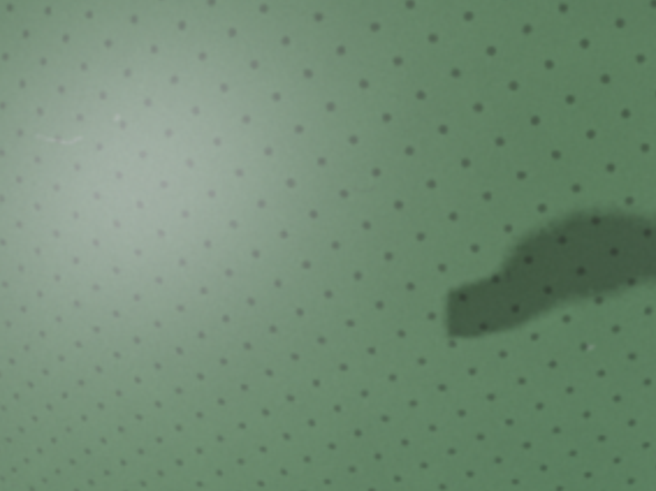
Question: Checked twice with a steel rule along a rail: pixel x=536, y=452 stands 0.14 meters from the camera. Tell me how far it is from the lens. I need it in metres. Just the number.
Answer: 0.14

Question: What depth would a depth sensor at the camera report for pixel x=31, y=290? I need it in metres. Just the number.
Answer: 0.153

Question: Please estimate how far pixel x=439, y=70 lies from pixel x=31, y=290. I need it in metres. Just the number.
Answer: 0.104

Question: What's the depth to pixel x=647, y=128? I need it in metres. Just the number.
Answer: 0.113

